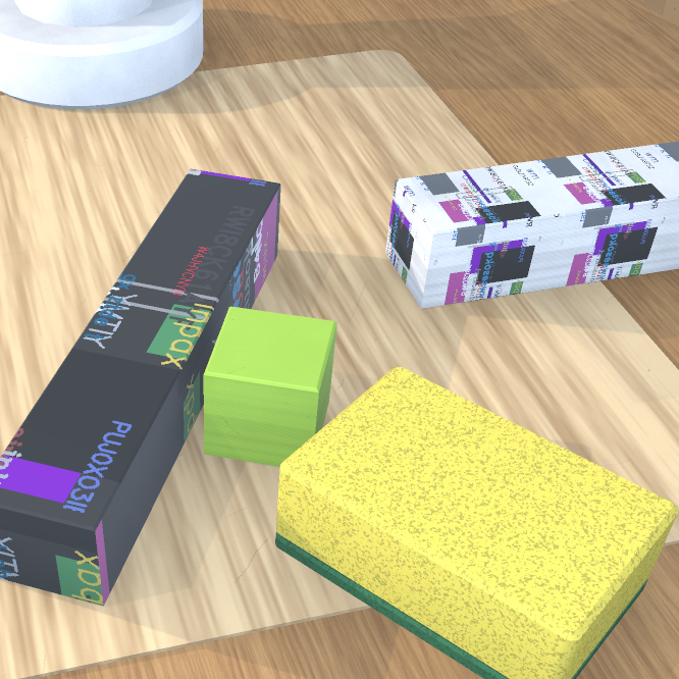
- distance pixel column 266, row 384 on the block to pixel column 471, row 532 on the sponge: 3 in
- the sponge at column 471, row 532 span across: 3 in
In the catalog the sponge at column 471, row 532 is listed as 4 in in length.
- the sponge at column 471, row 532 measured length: 4 in
